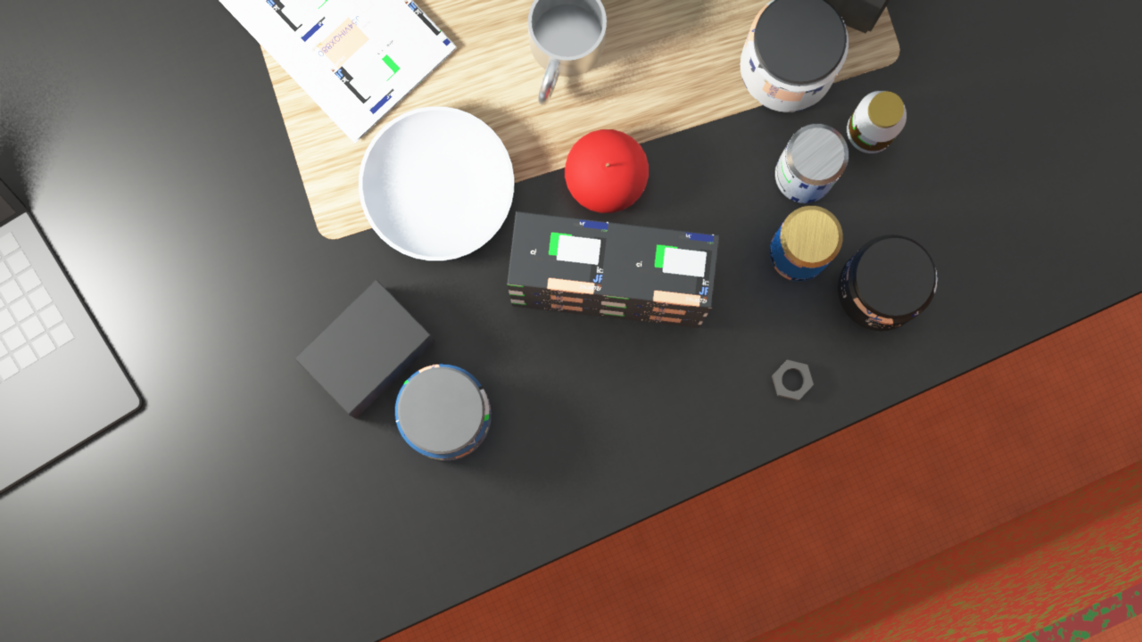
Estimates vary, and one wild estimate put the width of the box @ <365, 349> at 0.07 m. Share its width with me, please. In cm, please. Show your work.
Distance from the camera: about 241.7 cm
Opposite edges: (324, 389), (406, 309)
Span in pixels = sqrt((406 - 324)^2 + (389 - 309)^2) = 115 px
Focal length: about 2800 px
Actual span = distance from the camera * span in pixels / focal length = 241.7 * 115 / 2800 = 9.9 cm
